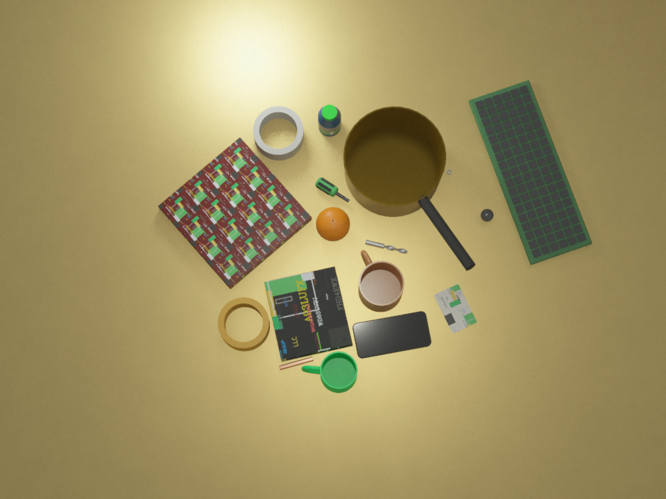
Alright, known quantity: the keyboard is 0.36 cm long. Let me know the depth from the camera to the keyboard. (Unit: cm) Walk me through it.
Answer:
0.36 cm can't be right, so I'll go by the picture.
True size: about 35.7 cm
Edges: (498, 90), (561, 254)
Size in pixels = sqrt((561 - 498)^2 + (254 - 90)^2) = 176 px
Focal length: about 1580 px
Depth = focal length * true size / size in pixels = 1580 * 35.7 / 176 = 320.5 cm
